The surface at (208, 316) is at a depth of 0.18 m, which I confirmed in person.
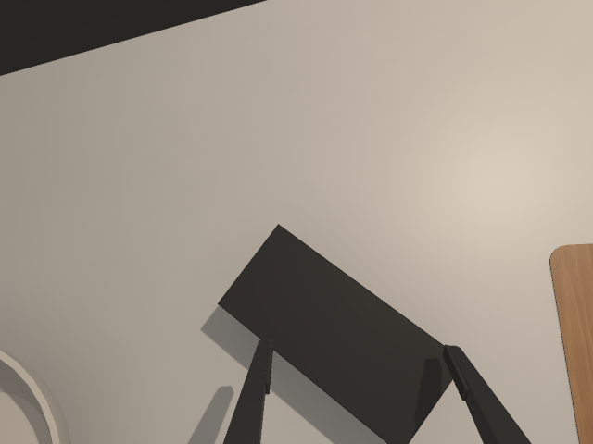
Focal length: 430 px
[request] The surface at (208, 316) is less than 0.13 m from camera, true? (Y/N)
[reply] N
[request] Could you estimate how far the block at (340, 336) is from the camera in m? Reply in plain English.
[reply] The depth is 0.15 m.
